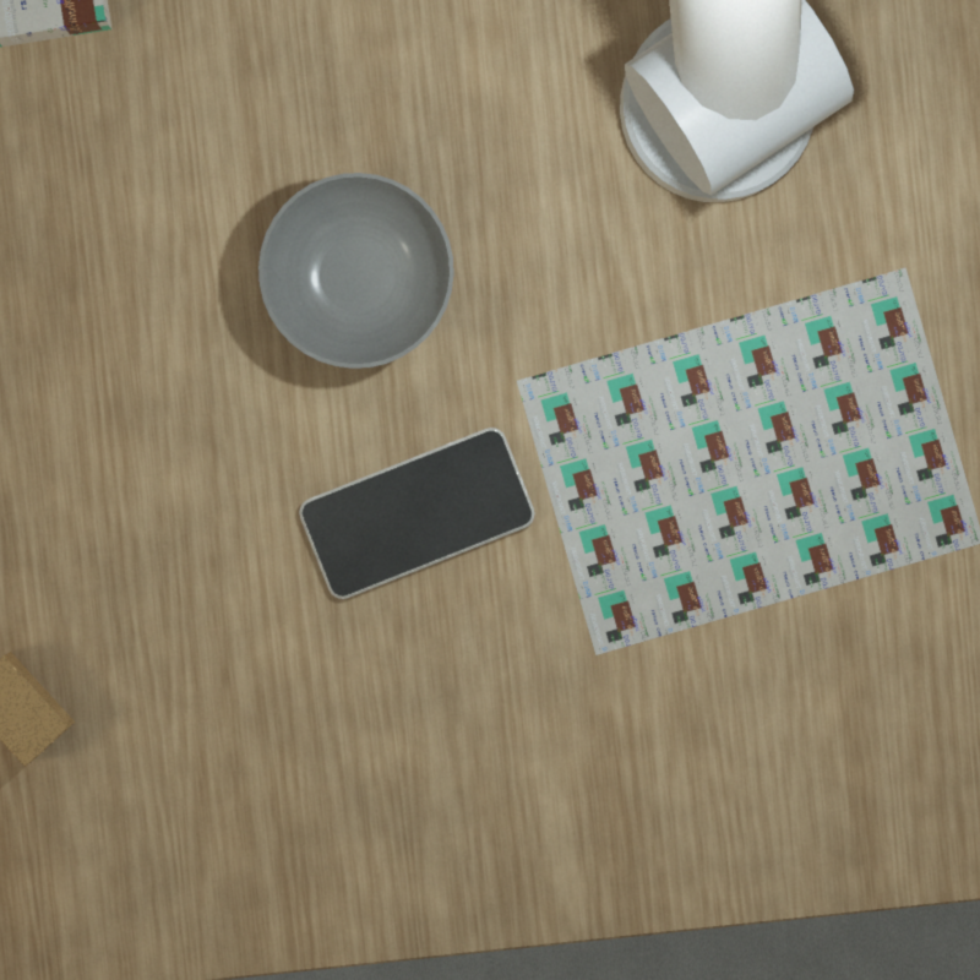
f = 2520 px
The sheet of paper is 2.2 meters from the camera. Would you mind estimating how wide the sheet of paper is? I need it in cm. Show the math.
Depth = 220.0 cm (your figure)
Edge pixels: (711, 325), (790, 598)
Size in the image = sqrt((790 - 711)**2 + (598 - 325)**2) = 284 px
Physical size = depth * size in the image / focal length = 220.0 * 284 / 2520 = 24.8 cm
